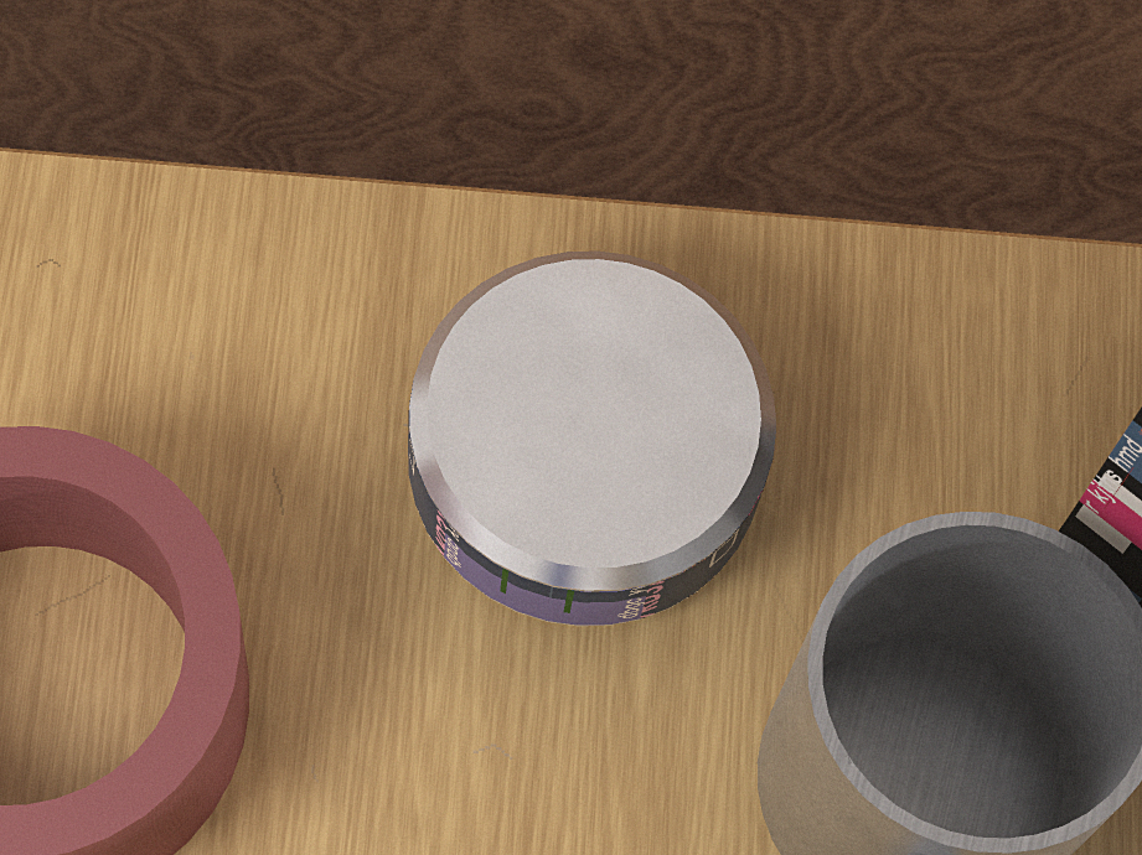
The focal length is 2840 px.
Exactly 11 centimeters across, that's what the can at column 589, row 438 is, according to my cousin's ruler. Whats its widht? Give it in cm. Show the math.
Physical span ≈ 11.0 cm (from the question)
Answer: 11.0 cm
